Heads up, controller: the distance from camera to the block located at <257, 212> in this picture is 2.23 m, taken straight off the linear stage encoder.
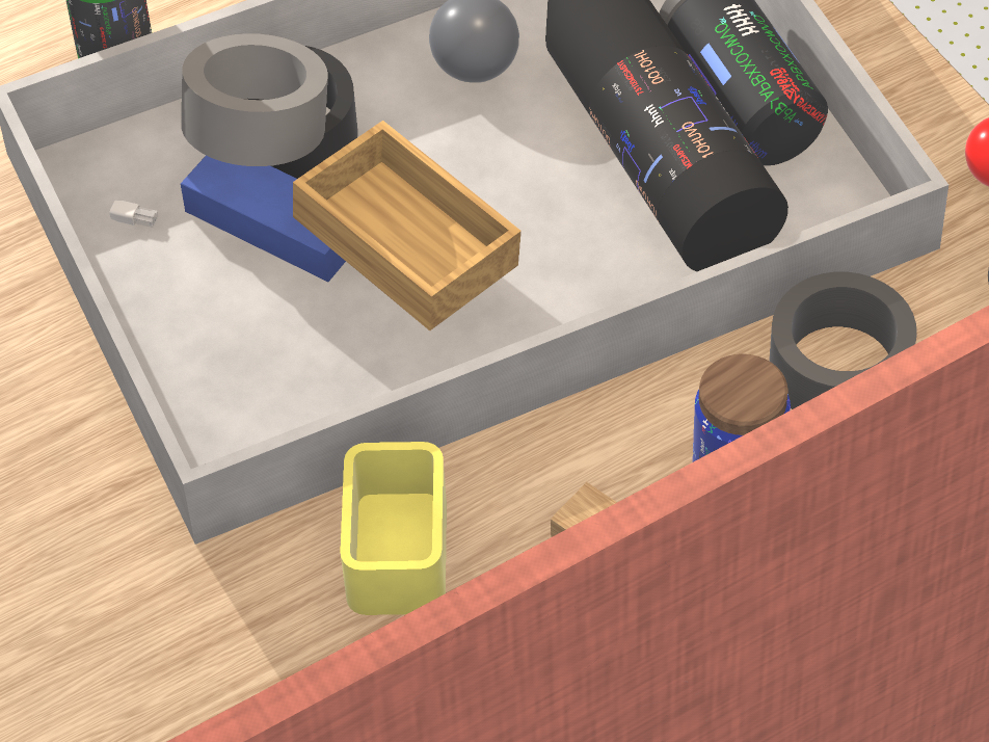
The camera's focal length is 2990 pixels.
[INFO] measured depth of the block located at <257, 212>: 2.23 m
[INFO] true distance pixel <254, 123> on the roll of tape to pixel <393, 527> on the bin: 0.32 m
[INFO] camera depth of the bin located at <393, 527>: 2.1 m
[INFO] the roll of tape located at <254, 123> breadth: 0.11 m
